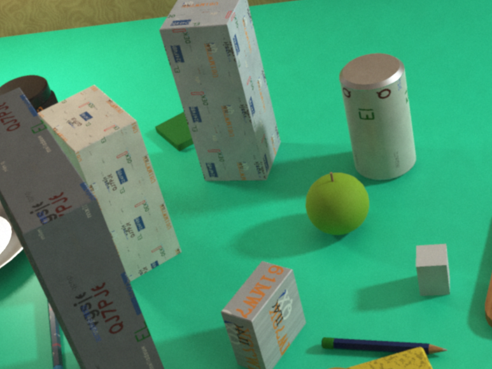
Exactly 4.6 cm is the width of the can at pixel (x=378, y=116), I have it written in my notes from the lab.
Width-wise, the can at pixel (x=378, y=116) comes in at 4.6 cm.
